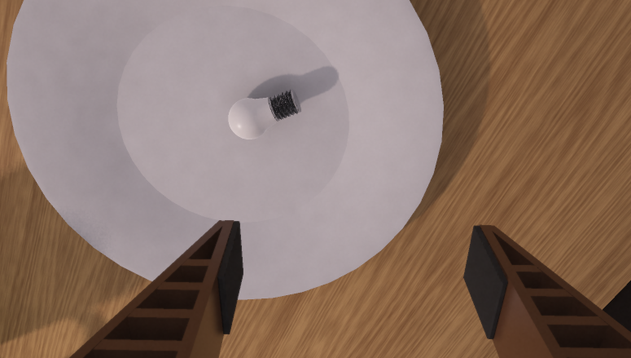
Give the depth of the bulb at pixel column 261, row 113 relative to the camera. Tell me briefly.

22.4 centimeters, roughly.

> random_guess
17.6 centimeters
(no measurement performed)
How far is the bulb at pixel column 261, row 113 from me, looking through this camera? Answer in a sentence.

That's 22.4 centimeters.

